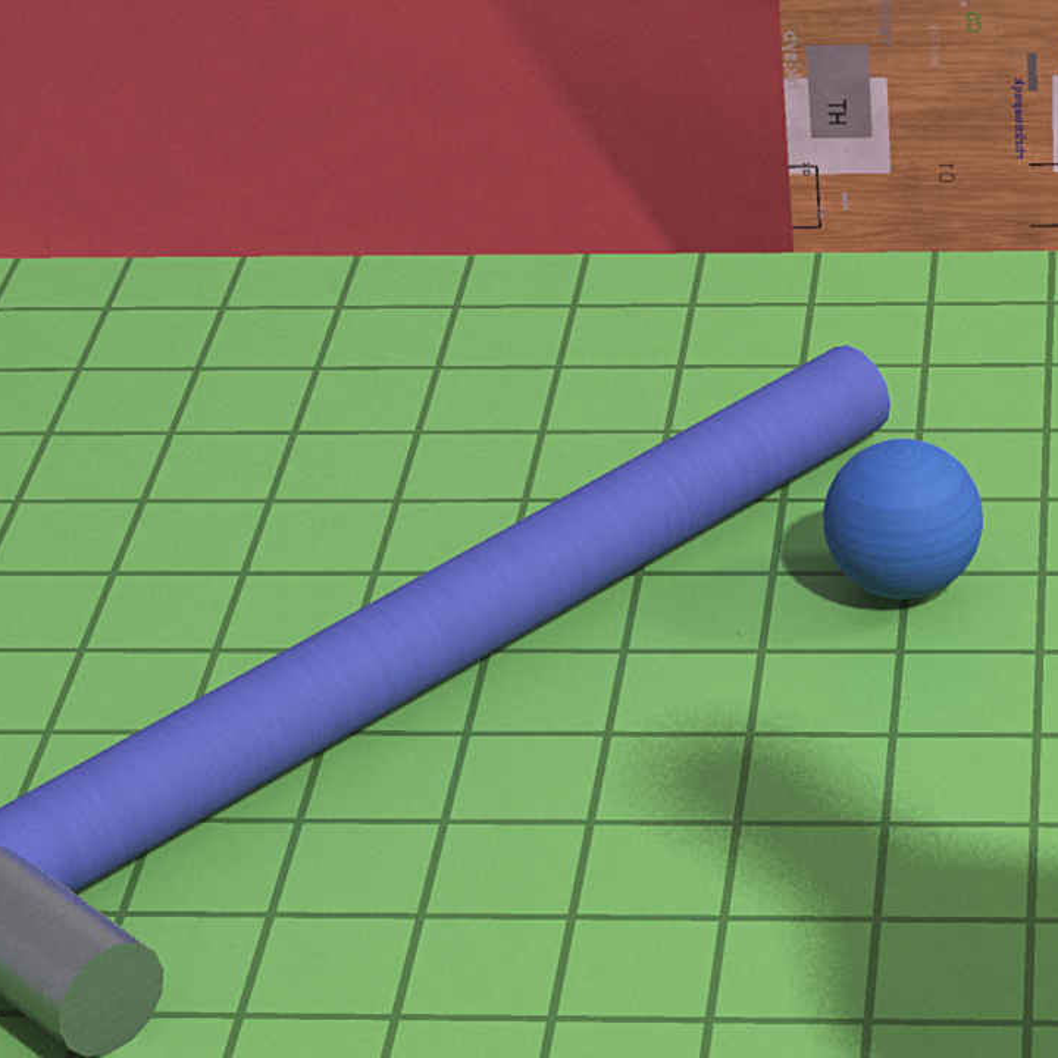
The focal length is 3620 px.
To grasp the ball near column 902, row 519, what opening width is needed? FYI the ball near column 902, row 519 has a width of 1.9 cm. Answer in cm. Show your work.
Physical size = 1.9 cm (given)
So the width is 1.9 cm.
